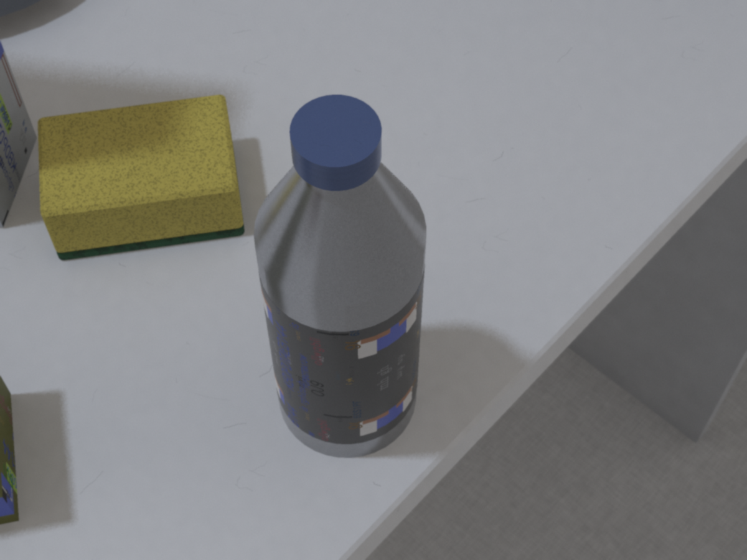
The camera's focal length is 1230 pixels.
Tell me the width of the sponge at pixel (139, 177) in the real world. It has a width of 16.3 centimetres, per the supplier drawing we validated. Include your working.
True span = 16.3 cm (as stated)
So the width is 16.3 cm.
